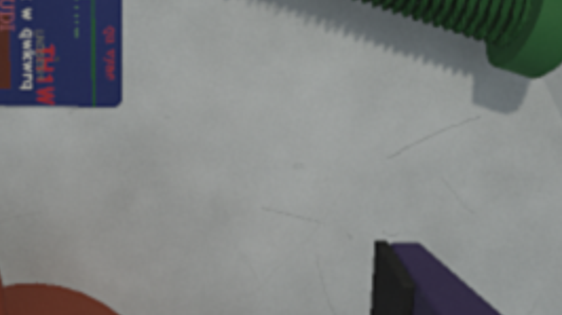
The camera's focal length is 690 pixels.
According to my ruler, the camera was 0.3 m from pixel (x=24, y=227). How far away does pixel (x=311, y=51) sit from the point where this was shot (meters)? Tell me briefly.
0.295 m from the camera.
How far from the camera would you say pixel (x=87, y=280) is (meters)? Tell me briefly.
Depth: 0.308 m.
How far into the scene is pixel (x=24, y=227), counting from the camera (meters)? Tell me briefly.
That's given as 0.3 m.
